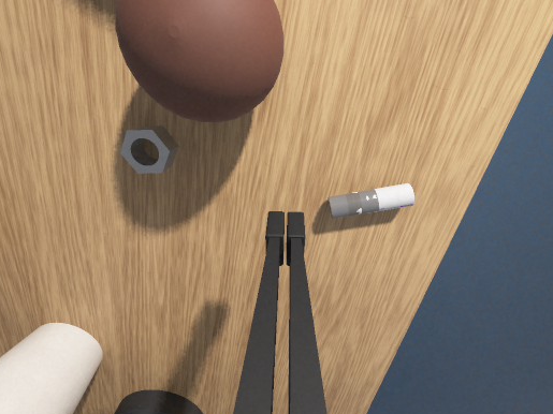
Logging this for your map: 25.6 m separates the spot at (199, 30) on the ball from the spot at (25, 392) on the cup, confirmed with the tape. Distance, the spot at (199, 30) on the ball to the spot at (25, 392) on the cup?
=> About 25.6cm, going by the photo. Is 25.6 m a typo?
